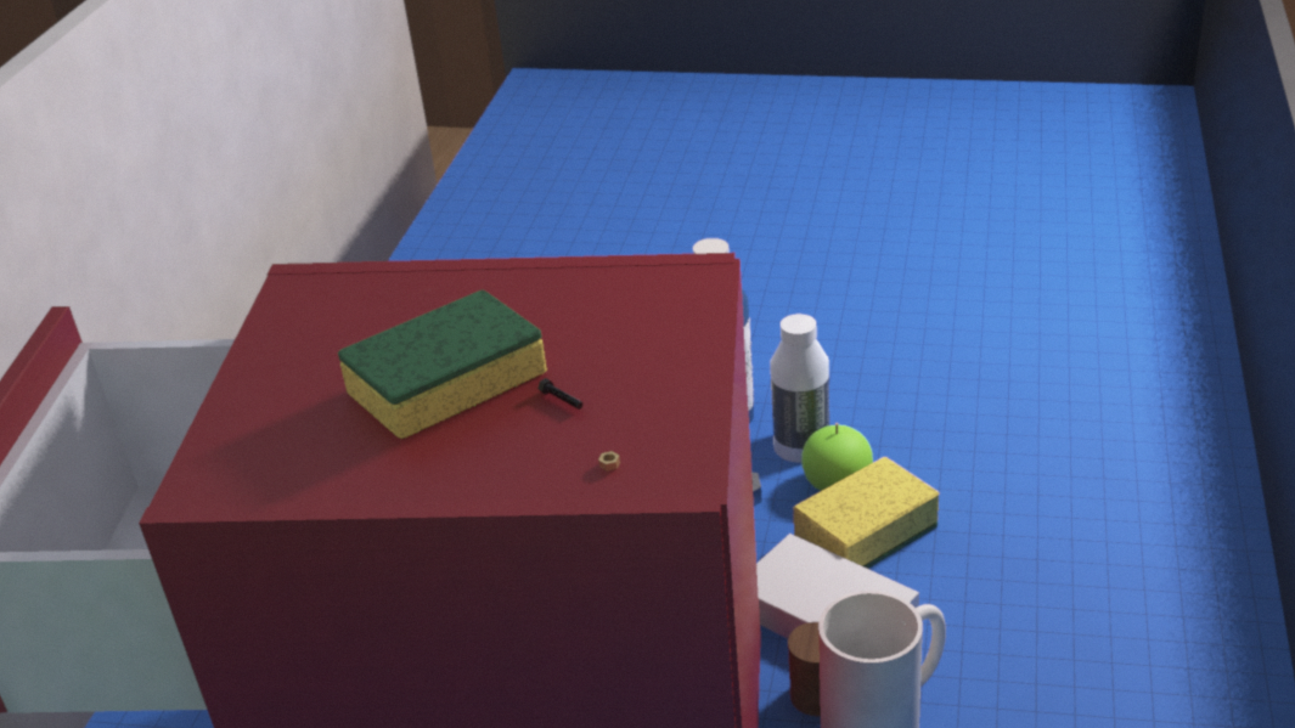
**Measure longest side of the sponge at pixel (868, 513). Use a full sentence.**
The overall length of the sponge at pixel (868, 513) works out to 4.2 inches.

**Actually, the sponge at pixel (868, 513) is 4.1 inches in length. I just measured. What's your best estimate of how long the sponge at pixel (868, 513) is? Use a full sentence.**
Along its longest axis, the sponge at pixel (868, 513) measures 4.1 inches.

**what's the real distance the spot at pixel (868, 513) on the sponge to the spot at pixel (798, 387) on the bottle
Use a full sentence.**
A string stretched from the spot at pixel (868, 513) on the sponge to the spot at pixel (798, 387) on the bottle would measure 5.2 inches.

